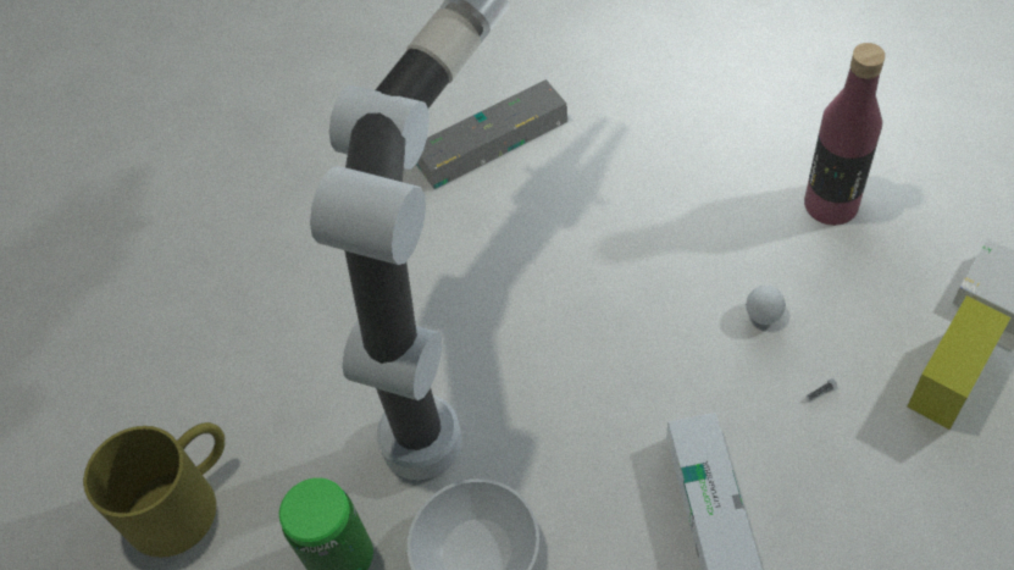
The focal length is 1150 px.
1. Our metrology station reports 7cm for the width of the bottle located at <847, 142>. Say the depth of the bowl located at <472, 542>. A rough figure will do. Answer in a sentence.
That's 128cm.
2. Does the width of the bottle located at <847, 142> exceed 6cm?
Yes.
